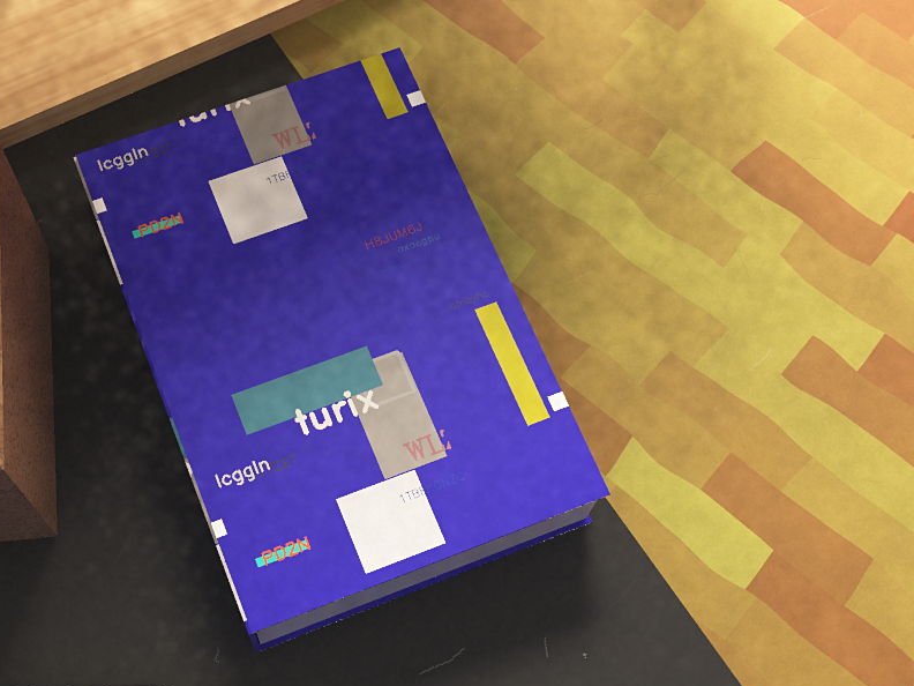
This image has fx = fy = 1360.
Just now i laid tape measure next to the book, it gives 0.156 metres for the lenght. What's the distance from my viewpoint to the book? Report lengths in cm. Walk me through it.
True size = 15.6 cm (from the question)
Opposite edges: (253, 95), (436, 582)
Size in pixels = sqrt((436 - 253)**2 + (582 - 95)**2) = 520 px
Depth = focal length * true size / size in pixels = 1360 * 15.6 / 520 = 40.8 cm
